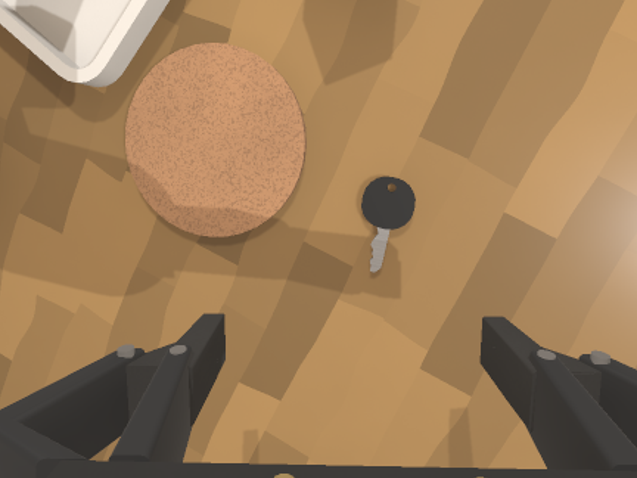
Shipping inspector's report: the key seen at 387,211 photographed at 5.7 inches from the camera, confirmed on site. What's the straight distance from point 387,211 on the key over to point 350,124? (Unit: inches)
1.4 inches
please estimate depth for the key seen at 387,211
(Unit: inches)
5.7 inches
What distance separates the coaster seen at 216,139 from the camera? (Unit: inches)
5.9 inches
